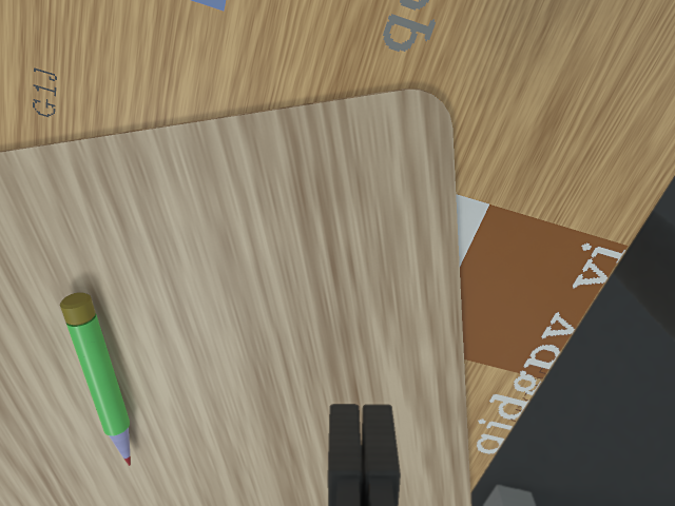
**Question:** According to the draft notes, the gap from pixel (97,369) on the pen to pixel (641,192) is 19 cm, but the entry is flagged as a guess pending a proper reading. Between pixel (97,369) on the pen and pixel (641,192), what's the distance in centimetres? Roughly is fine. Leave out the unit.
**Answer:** 21

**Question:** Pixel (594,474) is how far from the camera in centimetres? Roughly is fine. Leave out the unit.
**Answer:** 144

